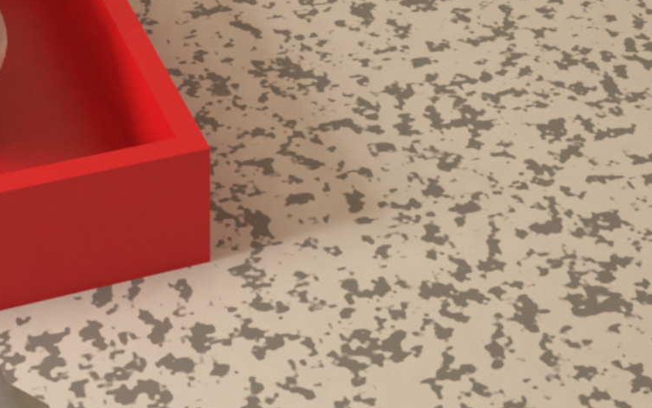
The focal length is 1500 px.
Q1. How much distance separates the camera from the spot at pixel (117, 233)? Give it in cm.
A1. 74.1 centimeters

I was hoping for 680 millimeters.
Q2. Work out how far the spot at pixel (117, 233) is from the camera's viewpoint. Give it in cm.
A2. 74.1 centimeters

